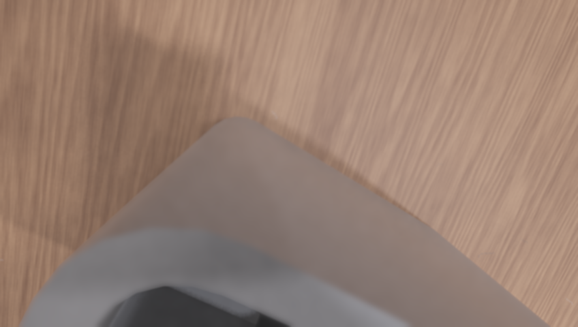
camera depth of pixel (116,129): 102 mm
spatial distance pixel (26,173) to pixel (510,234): 190 mm
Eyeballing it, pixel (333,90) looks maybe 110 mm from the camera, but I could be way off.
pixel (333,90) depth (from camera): 105 mm
